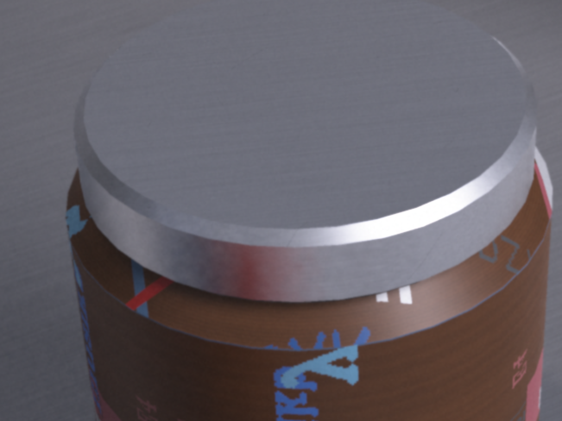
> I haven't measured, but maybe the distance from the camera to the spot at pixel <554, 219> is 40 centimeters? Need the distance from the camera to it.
45.2 centimeters
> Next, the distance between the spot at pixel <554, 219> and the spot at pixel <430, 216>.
17.7 centimeters
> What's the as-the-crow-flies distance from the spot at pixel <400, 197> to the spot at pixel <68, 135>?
22.4 centimeters
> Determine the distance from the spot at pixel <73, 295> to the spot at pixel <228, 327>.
15.5 centimeters
